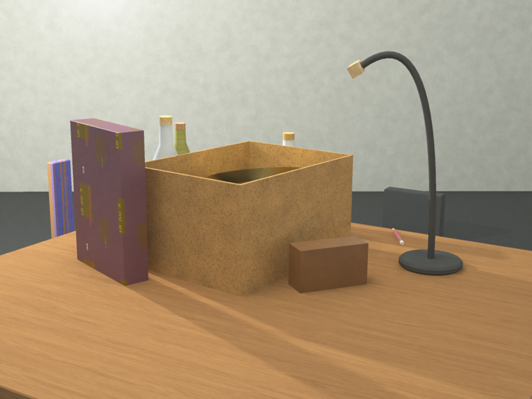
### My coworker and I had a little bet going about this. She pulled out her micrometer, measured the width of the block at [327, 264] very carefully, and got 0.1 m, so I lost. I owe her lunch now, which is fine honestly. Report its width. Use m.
0.1 m

